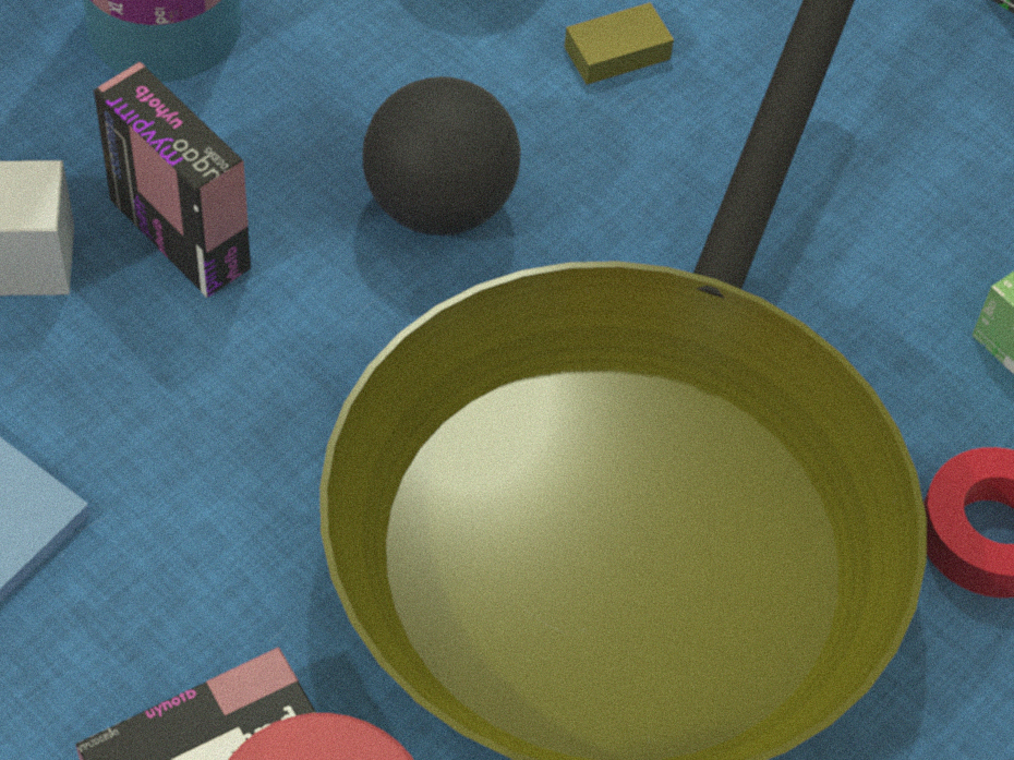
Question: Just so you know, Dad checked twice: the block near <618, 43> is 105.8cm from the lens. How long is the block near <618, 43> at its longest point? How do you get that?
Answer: Depth: about 105.8 cm (your figure)
Endpoints: (570, 57), (666, 28)
Span in pixels = sqrt((666 - 570)^2 + (57 - 28)^2) = 100 px
Focal length: about 2210 px
Physical span = depth * span in pixels / focal length = 105.8 * 100 / 2210 = 4.8 cm
